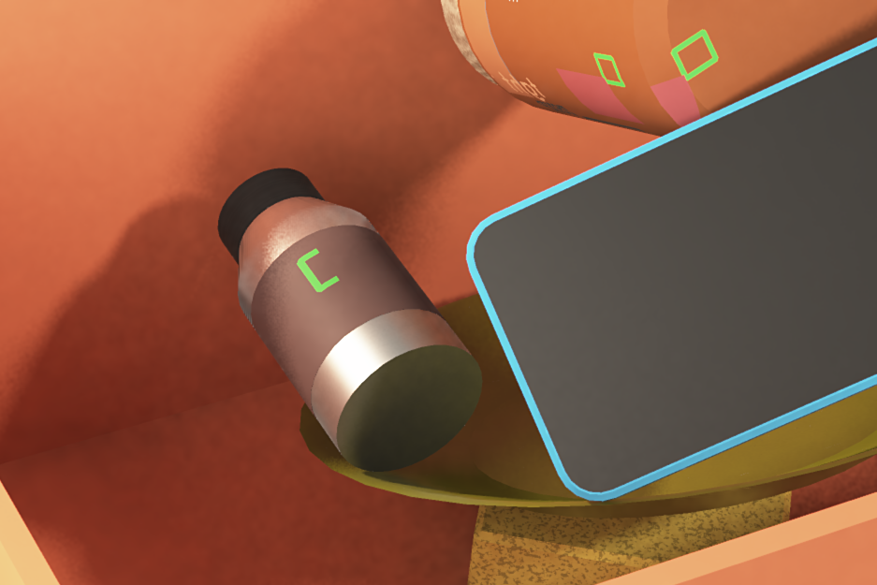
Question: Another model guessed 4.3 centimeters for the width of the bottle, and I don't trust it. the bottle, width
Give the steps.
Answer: Depth ≈ 74.9 cm
Opposite edges: (278, 363), (405, 268)
Size in the image = √((405 − 278)² + (363 − 268)²) = 159 px
Focal length ≈ 2840 px
Physical size = depth × size in the image ÷ focal length = 74.9 × 159 ÷ 2840 = 4.2 cm
